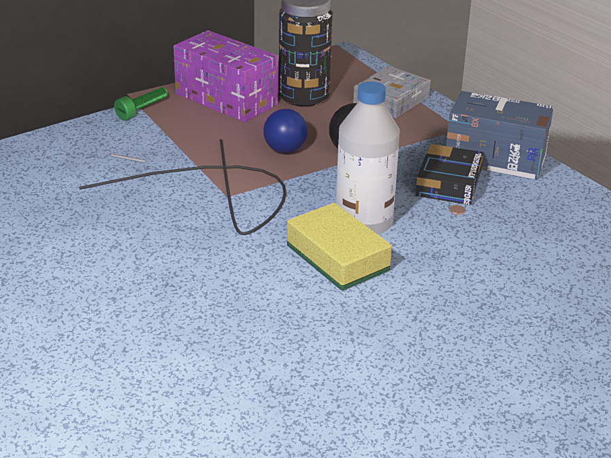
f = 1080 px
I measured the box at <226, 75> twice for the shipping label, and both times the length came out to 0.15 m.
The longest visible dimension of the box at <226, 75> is 0.15 m.
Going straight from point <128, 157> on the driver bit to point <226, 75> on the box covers 0.18 m.
